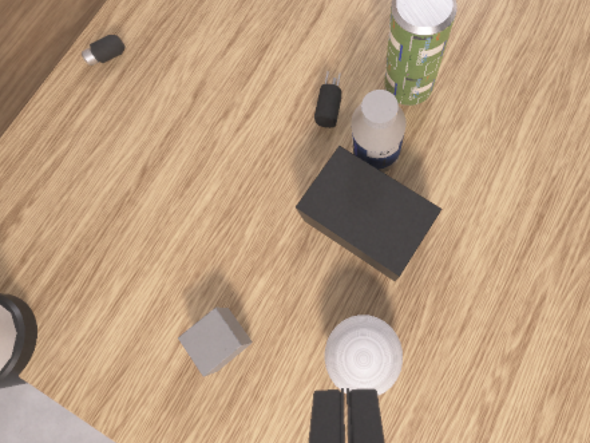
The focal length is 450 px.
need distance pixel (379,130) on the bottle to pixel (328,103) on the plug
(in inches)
3.8
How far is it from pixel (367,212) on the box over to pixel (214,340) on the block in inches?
6.8
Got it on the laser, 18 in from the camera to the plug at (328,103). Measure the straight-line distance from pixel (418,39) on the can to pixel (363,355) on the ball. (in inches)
10.4
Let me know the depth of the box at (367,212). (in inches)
15.6
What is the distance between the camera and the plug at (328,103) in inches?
18
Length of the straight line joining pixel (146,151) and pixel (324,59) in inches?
8.8
